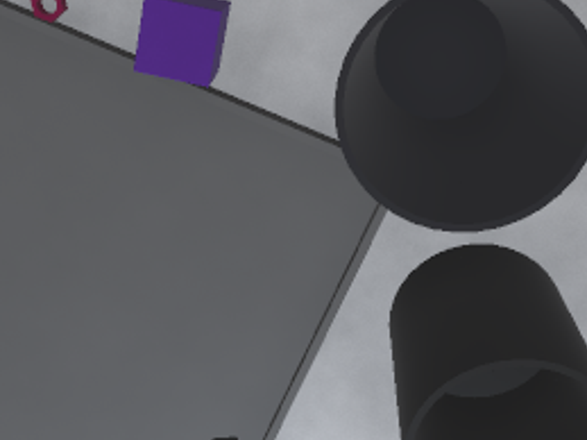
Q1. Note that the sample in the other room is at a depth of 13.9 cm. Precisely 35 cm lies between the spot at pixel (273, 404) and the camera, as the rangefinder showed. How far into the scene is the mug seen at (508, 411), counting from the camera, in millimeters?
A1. 330 mm

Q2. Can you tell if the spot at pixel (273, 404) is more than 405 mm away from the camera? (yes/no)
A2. no

